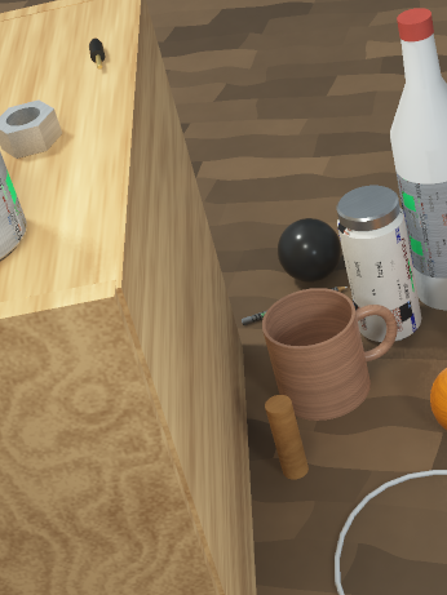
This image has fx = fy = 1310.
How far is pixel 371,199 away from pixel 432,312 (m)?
around 0.155m
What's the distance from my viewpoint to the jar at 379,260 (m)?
around 1.213m
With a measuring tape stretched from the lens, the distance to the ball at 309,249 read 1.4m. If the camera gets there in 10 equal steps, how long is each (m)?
0.14m
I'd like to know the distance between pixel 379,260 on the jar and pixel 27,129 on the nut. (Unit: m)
around 0.455m
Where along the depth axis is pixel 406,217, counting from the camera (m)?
around 1.318m
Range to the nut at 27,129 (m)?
around 0.924m
